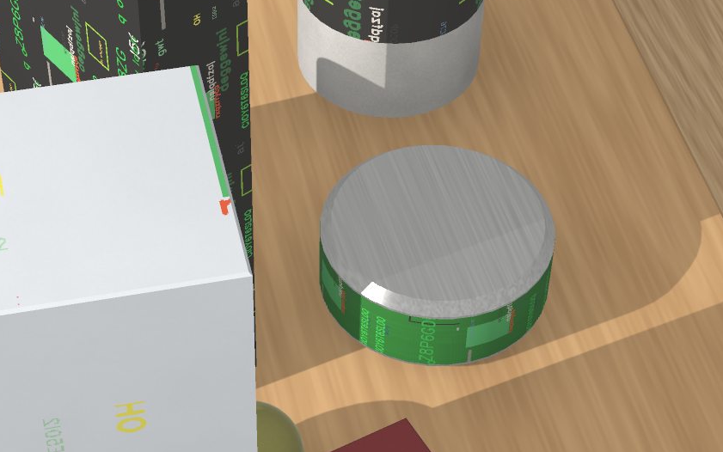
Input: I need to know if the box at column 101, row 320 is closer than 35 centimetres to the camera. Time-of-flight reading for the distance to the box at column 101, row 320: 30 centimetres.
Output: Yes
